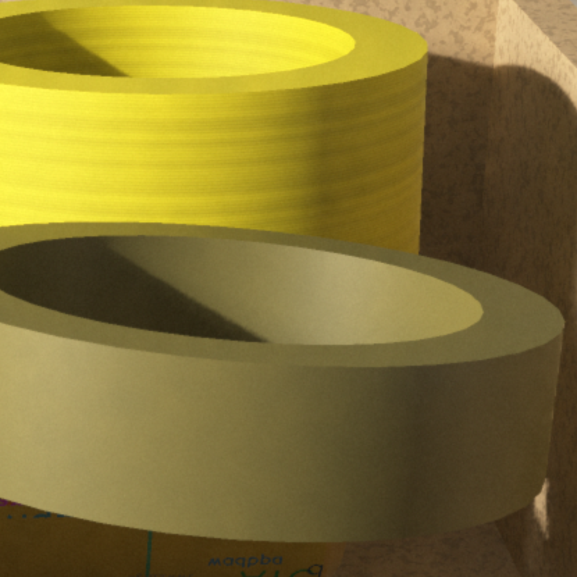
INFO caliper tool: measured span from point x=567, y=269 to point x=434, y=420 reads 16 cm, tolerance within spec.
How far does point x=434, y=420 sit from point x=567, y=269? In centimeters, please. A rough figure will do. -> 16
